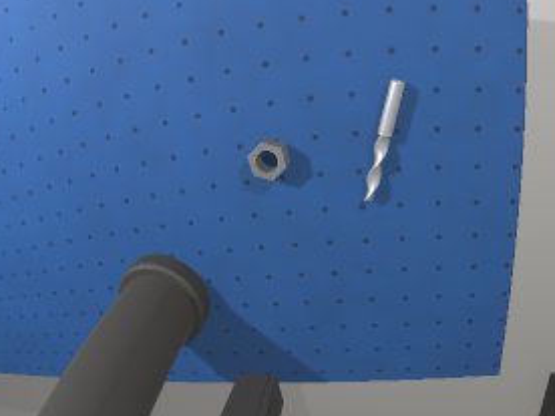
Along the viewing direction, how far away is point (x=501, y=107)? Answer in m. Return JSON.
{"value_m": 0.267}

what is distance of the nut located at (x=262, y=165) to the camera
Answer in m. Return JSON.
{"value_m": 0.323}

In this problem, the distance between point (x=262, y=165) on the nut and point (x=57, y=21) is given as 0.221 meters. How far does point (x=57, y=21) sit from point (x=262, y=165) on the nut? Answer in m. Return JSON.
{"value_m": 0.221}

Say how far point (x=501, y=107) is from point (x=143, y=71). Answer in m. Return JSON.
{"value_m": 0.262}

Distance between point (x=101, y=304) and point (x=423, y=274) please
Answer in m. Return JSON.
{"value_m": 0.326}

